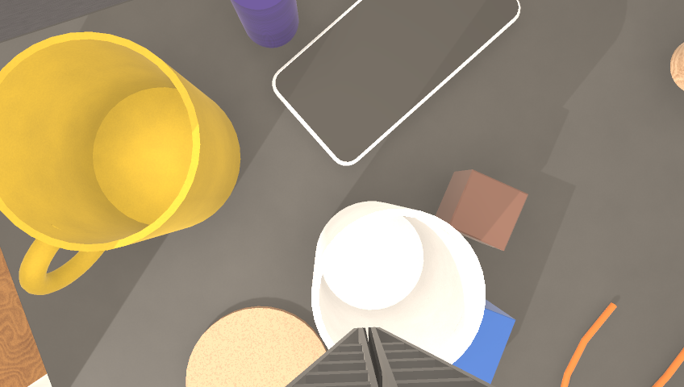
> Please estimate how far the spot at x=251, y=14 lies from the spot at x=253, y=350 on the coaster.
190 mm
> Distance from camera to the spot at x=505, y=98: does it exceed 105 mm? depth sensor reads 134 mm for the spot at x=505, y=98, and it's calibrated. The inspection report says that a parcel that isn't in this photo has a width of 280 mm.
Yes
